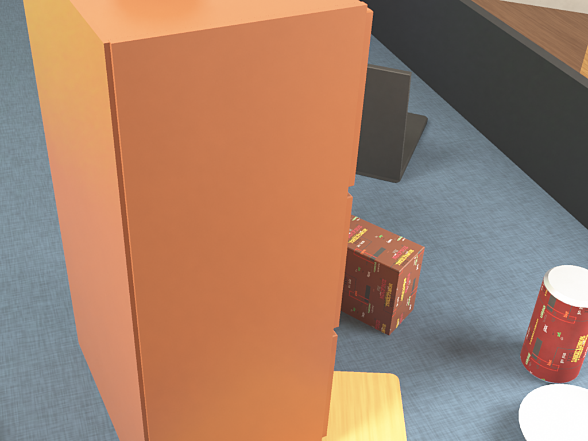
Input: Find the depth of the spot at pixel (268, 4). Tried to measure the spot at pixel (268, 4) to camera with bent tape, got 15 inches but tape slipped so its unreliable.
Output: 19 inches
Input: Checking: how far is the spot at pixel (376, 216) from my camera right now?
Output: 44 inches
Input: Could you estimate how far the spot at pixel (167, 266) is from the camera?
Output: 21 inches
